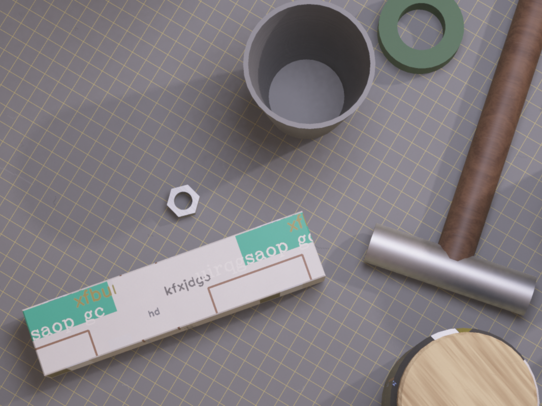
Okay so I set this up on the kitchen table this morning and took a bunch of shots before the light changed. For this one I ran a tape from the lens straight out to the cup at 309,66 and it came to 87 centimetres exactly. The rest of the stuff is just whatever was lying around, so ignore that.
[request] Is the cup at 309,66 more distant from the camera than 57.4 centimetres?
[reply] Yes.
